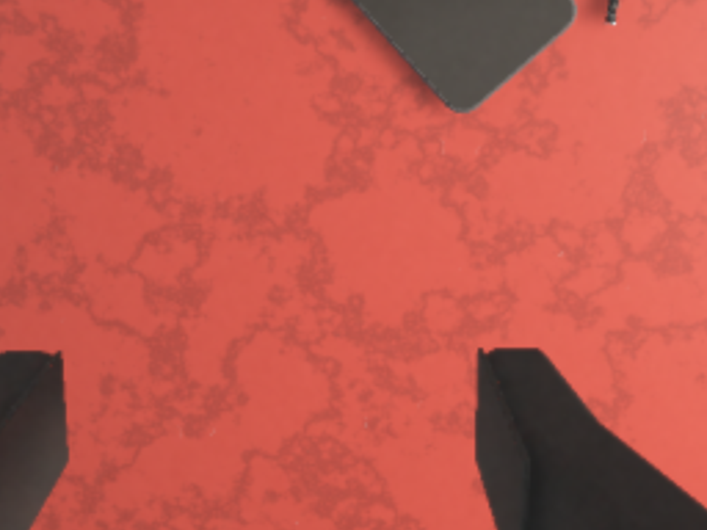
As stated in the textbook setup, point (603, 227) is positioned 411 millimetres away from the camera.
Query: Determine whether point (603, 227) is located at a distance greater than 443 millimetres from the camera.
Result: no
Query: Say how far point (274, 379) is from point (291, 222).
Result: approx. 74 millimetres
